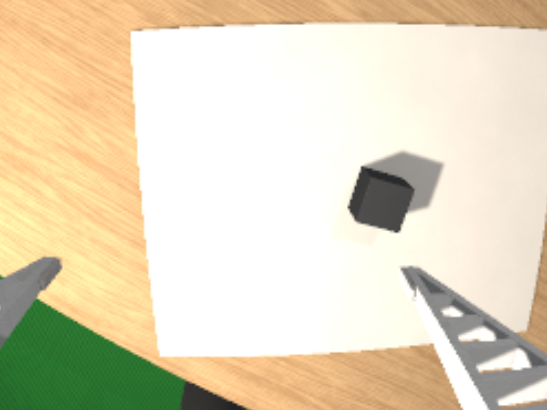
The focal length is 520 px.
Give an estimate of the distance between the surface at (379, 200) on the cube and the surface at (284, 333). 13.7 centimeters or so.
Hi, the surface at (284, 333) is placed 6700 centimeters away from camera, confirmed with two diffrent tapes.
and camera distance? Roughly 40.4 centimeters. The 6700 centimeters figure must have the wrong number or unit.
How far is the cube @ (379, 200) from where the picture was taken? I'd say 34 centimeters.
